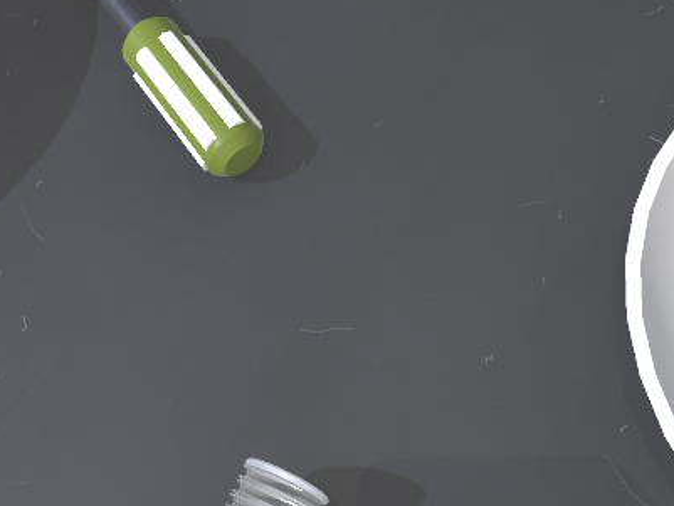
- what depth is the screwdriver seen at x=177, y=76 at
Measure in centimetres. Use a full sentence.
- The range from the camera to the screwdriver seen at x=177, y=76 is 24.4 cm.
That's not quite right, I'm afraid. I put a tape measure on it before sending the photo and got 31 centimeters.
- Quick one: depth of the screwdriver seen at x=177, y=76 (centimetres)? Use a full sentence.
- The distance between the lens and the screwdriver seen at x=177, y=76 is 31 cm.
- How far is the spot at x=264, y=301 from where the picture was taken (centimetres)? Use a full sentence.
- In camera coordinates, the spot at x=264, y=301 has a depth of 30 cm.
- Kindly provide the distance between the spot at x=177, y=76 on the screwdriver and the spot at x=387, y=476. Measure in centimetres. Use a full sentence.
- The distance from the spot at x=177, y=76 on the screwdriver to the spot at x=387, y=476 is 14.1 cm.
